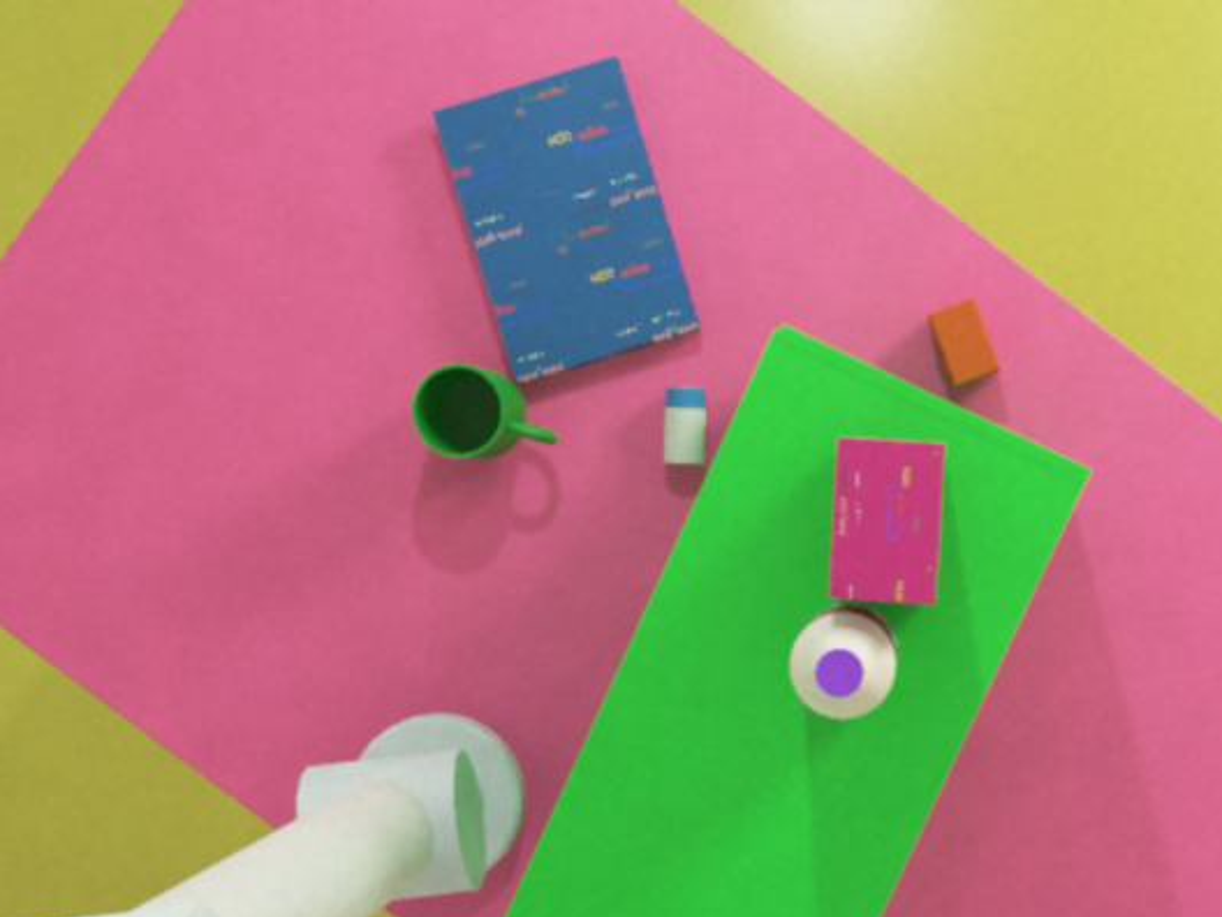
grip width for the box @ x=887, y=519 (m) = 0.07
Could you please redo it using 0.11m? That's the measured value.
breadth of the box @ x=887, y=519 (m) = 0.11
